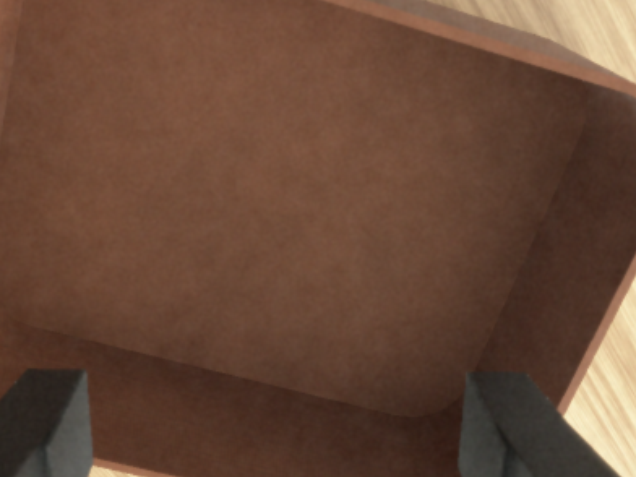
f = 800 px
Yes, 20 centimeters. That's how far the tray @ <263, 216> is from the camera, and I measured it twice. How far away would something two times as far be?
40 centimeters
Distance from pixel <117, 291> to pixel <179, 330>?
approximately 1.9 centimeters
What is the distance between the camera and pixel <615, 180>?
approximately 17.4 centimeters
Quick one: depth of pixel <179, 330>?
approximately 21.2 centimeters
